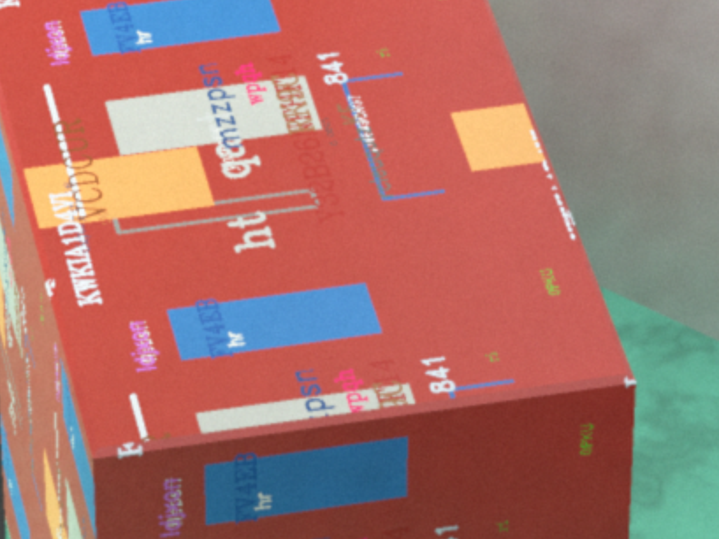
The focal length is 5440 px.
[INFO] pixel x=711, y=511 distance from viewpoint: 0.716 meters
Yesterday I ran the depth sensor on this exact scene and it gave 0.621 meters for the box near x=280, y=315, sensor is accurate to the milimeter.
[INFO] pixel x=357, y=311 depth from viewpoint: 0.622 meters
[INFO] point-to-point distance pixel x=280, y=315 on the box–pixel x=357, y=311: 0.009 meters
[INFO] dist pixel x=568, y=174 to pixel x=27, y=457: 0.105 meters
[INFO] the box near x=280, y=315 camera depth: 0.621 meters
